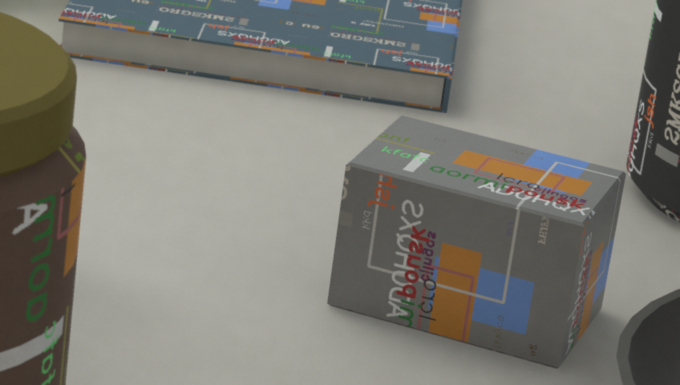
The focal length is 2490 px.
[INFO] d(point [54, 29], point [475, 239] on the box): 258 mm.
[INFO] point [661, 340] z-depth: 653 mm.
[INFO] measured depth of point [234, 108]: 838 mm.
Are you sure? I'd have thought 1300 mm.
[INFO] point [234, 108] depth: 838 mm.
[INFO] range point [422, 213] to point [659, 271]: 105 mm.
